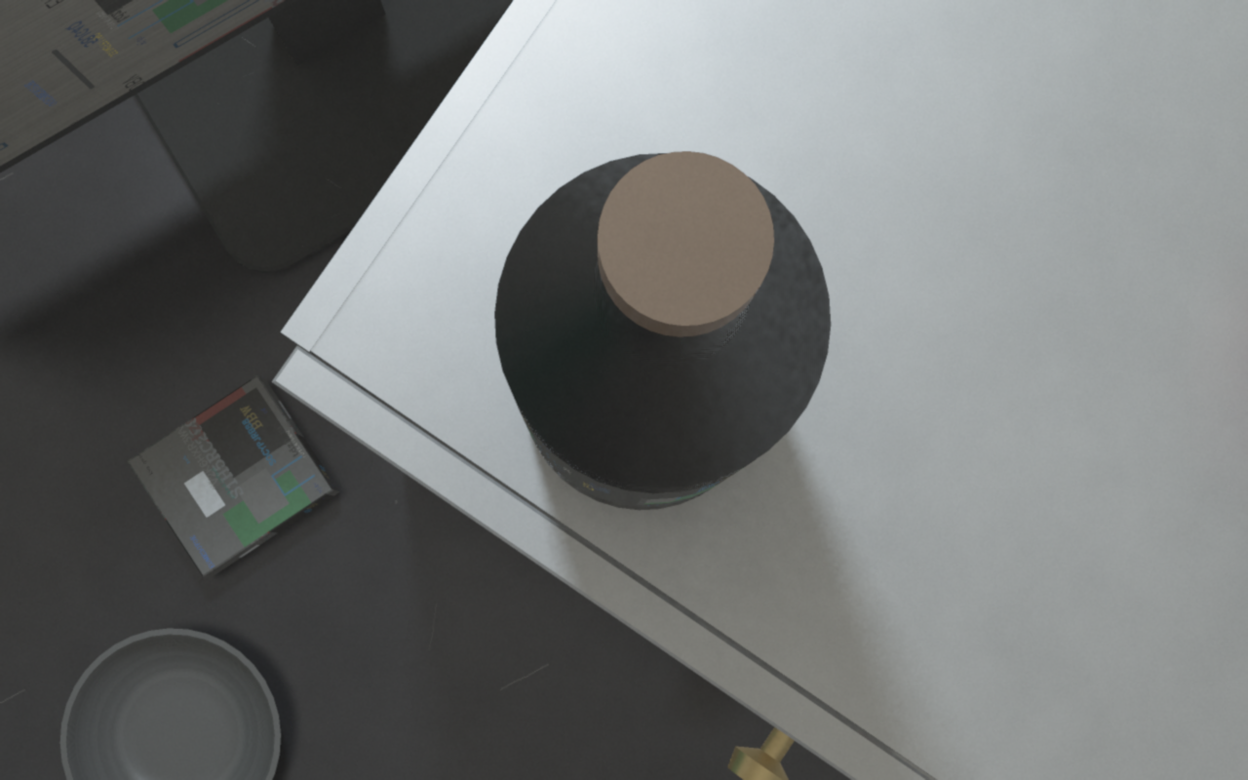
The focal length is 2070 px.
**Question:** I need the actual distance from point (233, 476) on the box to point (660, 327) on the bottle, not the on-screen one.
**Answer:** 742 mm.

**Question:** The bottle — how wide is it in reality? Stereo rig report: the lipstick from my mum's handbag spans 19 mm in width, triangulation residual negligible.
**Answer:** 75 mm.

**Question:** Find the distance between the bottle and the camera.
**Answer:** 357 mm.

